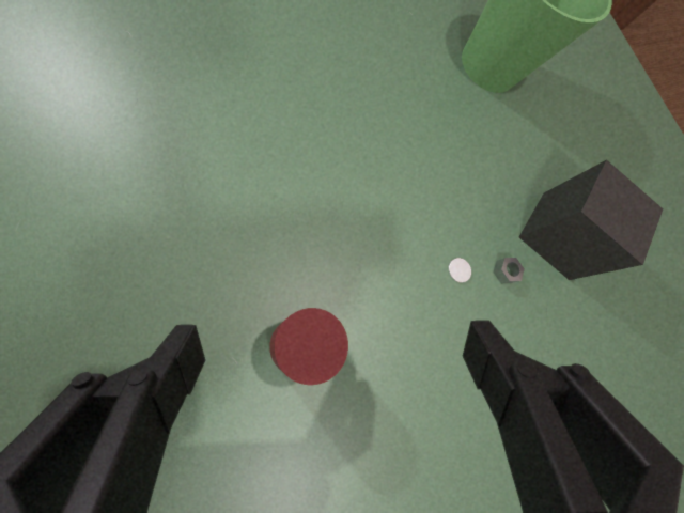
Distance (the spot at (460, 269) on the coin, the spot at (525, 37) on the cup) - 19.2 cm.
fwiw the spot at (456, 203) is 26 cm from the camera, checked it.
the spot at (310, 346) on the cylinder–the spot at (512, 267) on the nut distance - 18 cm.
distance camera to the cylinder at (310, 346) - 15.4 cm.
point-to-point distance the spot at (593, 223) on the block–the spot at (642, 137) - 21.7 cm.
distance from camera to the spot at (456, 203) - 26 cm.
